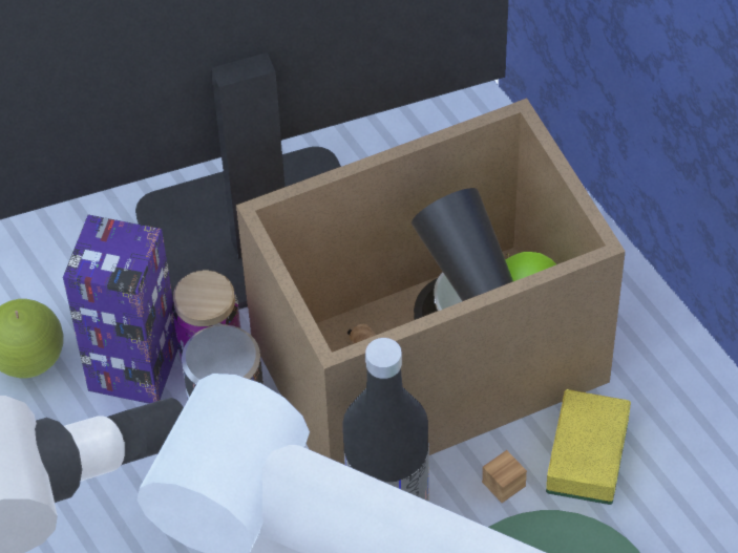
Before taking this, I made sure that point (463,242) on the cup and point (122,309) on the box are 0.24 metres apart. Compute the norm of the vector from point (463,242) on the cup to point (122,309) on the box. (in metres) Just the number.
0.24
